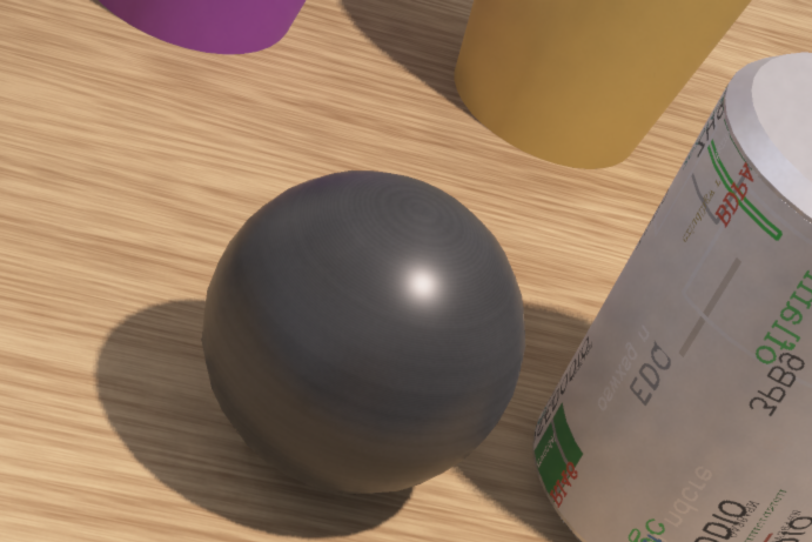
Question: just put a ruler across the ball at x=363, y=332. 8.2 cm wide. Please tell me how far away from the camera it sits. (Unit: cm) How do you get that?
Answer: Real span = 8.2 cm (from the question)
Edge pixels: (202, 332), (524, 332)
Span in the image = 524 - 202 = 322 px
Focal length ≈ 2140 px
Distance from the camera = focal length · real span / span in the image = 2140 · 8.2 / 322 = 54.5 cm
